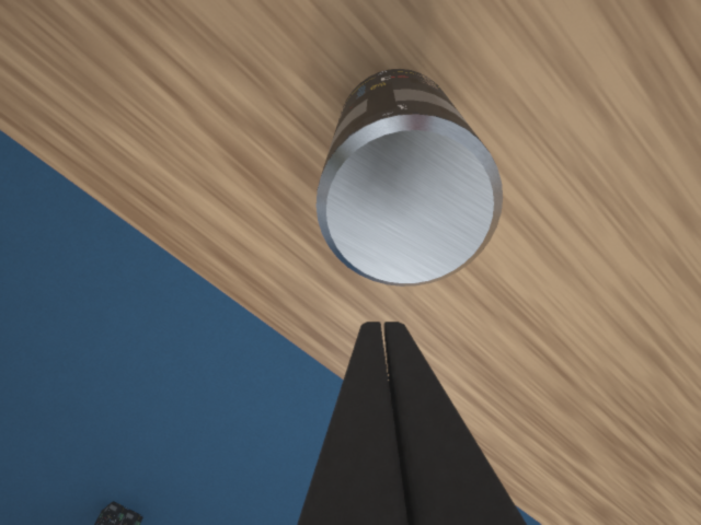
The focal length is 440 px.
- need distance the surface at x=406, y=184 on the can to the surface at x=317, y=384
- About 133 cm.
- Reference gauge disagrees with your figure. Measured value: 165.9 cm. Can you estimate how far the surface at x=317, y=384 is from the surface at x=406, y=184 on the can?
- 165.9 cm.
